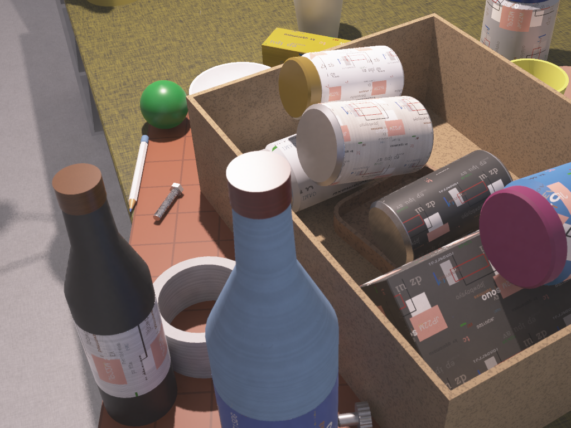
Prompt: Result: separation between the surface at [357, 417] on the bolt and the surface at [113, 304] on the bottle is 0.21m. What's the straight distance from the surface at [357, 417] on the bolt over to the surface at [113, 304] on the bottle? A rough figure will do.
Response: 0.21m.

